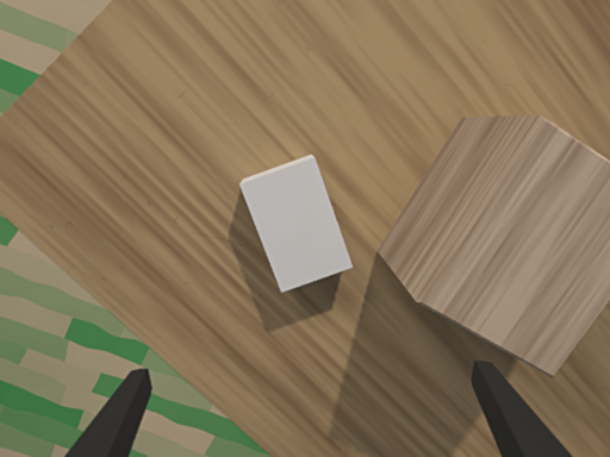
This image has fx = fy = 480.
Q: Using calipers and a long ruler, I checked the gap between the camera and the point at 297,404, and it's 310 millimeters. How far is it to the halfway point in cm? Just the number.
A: 15.5
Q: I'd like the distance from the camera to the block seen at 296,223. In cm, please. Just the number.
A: 25.8
